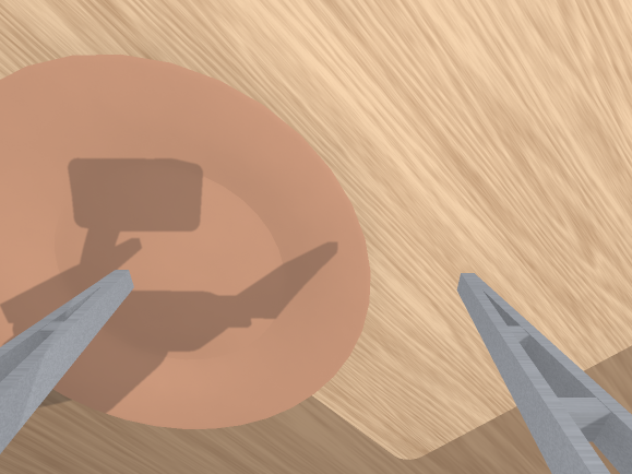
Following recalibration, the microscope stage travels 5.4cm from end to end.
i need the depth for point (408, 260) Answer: 20.9cm
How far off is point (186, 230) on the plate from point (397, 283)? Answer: 13.3cm
